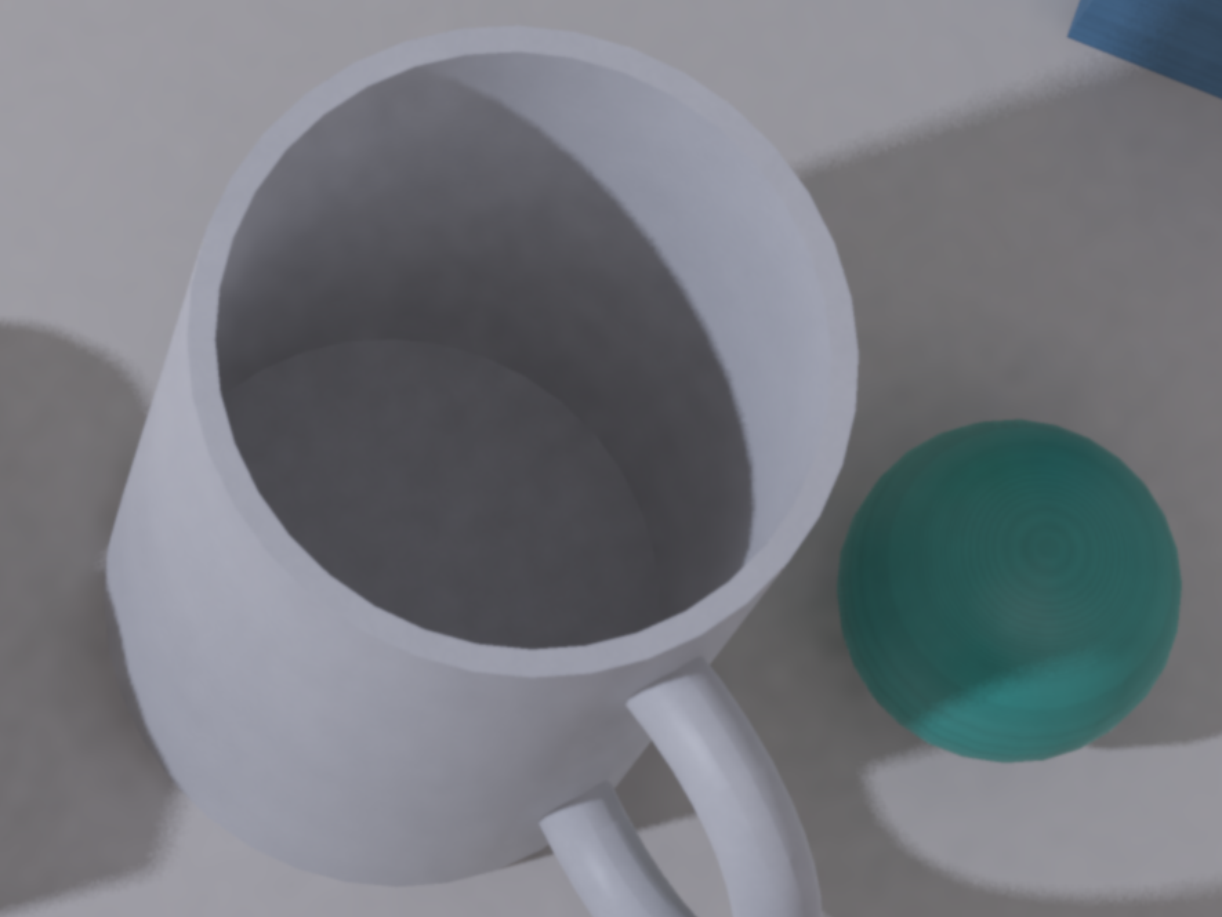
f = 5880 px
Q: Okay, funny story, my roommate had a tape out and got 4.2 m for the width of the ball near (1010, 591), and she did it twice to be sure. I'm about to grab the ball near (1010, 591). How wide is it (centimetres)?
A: Roughly 4.2 cm. The 4.2 m figure must have the wrong number or unit.
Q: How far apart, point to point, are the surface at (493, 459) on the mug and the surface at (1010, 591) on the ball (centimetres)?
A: roughly 7.3 cm
